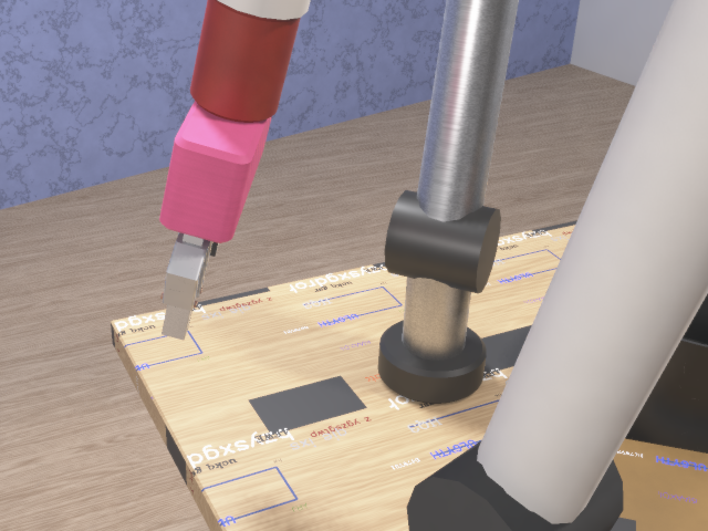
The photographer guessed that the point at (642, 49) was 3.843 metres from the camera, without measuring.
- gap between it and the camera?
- 3.988 metres
